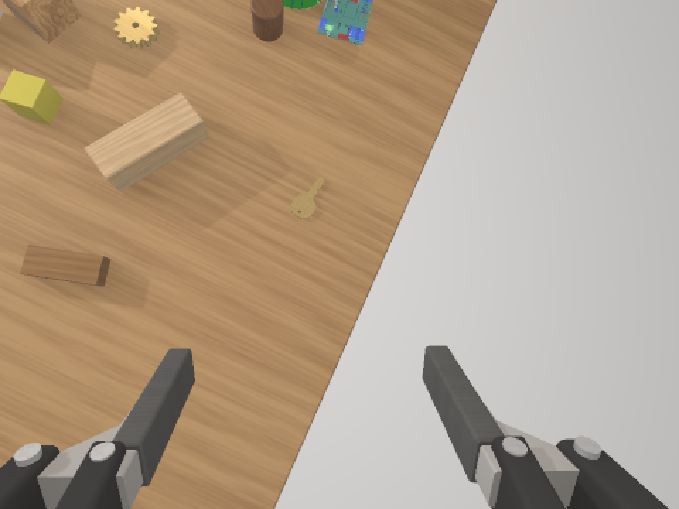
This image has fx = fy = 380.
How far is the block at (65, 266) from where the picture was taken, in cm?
I'd say 33 cm.

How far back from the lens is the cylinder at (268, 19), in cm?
39.3 cm or so.

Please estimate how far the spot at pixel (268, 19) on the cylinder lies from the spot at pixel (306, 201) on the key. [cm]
Close to 19.5 cm.

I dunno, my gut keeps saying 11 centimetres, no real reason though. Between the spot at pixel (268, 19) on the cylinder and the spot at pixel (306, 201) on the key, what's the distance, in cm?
19.5 cm

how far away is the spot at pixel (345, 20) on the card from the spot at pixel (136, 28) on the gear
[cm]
approx 23.3 cm

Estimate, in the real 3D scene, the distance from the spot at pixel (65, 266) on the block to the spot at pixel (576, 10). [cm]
175.7 cm

